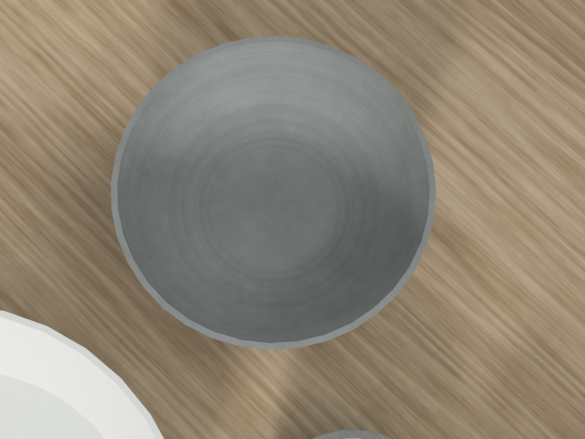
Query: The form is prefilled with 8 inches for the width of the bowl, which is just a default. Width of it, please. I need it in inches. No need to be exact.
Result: 6 inches
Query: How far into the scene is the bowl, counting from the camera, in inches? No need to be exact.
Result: 20 inches
